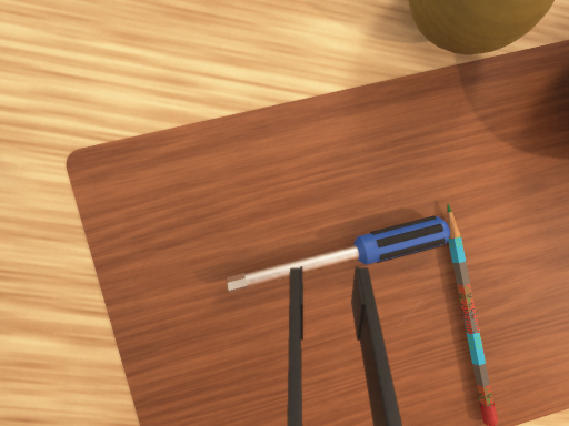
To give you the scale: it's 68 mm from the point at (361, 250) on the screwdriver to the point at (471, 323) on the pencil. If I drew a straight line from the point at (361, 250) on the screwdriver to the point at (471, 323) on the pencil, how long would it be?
68 mm
